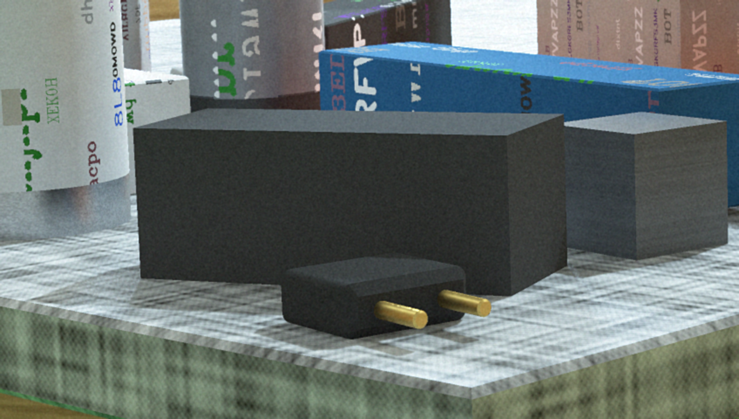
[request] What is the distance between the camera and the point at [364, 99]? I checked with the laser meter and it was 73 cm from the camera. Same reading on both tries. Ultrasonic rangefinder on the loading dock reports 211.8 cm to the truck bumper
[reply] Depth: 73 cm.
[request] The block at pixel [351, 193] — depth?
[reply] That's 54.7 cm.
